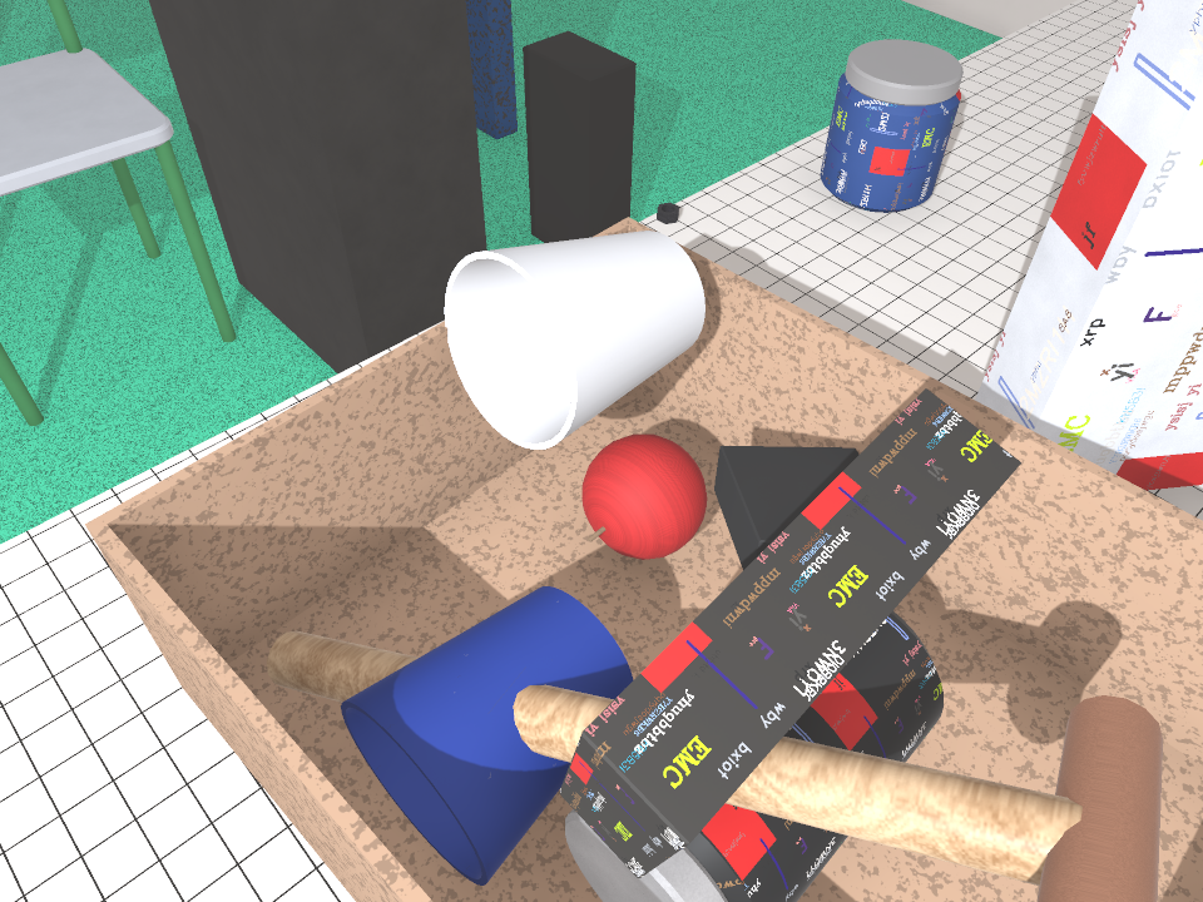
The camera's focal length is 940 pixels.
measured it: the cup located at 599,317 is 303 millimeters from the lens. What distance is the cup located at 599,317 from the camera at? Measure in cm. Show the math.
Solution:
Depth = 30.3 cm, as given
There's nothing to calculate: the depth is 30.3 cm.
